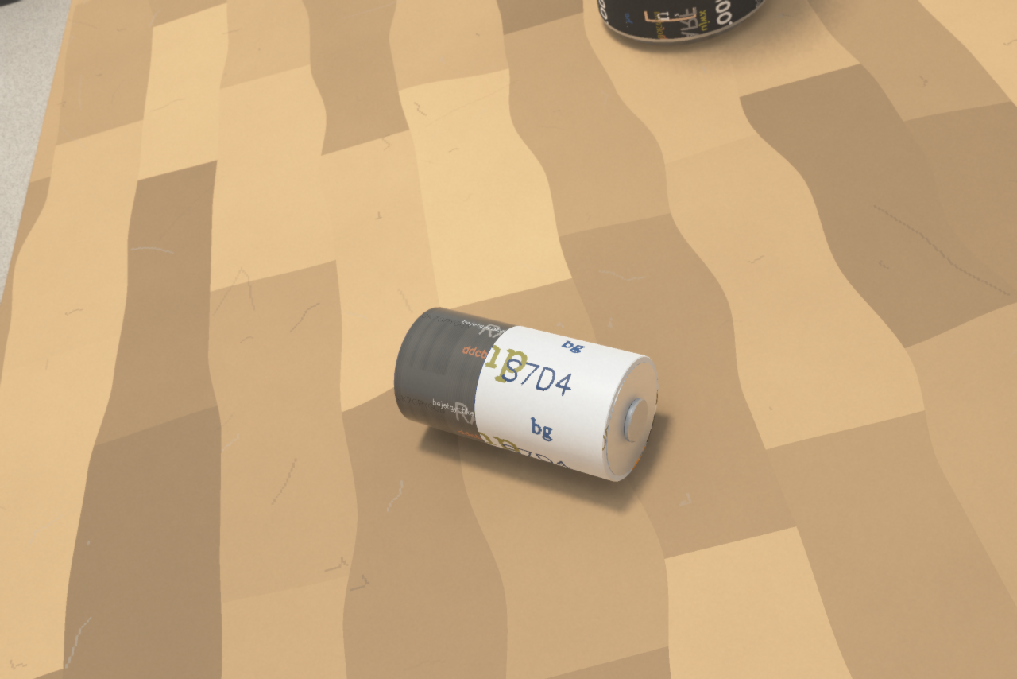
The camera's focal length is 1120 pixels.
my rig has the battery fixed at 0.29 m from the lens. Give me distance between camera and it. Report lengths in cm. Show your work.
Distance from the camera ≈ 29.0 cm, as given
There's nothing to calculate: the depth is 29.0 cm.
